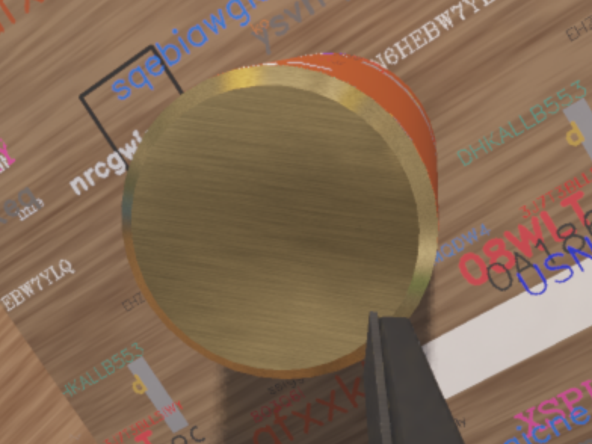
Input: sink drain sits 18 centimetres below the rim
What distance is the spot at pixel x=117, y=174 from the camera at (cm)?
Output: 30
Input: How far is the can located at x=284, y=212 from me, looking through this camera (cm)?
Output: 18
